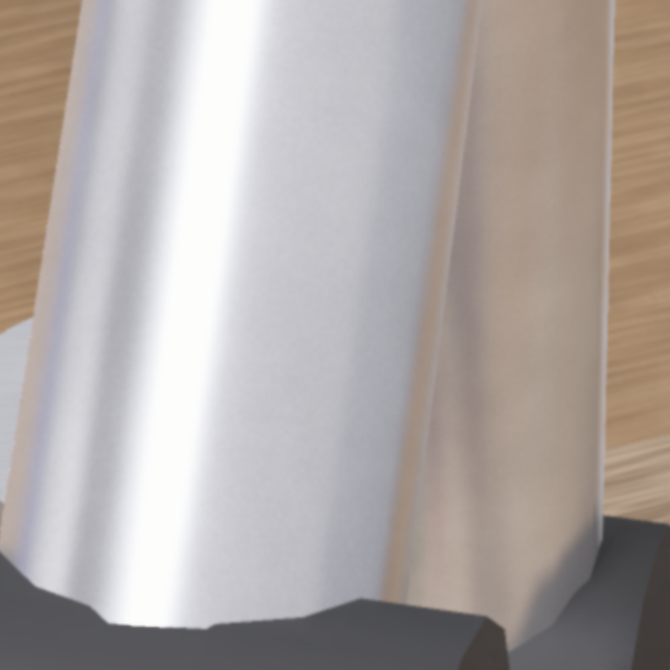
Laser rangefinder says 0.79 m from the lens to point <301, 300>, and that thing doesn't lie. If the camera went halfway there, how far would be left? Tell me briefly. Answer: That would be 0.395 m.
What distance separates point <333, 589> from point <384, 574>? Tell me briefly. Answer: Straight line: 0.016 m.
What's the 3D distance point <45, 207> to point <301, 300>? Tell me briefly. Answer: It comes to 2.734 m.
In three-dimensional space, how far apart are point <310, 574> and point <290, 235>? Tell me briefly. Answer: Straight line: 0.067 m.
